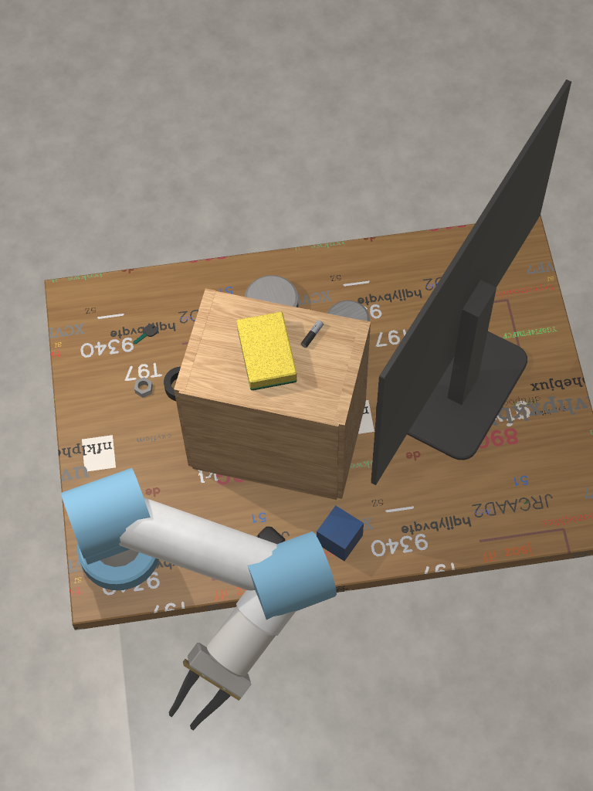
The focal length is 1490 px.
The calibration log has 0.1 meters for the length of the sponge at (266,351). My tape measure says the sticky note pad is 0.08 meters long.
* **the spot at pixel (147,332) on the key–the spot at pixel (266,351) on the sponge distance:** 0.37 meters
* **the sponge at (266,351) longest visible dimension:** 0.1 meters
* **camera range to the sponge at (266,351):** 1.97 meters
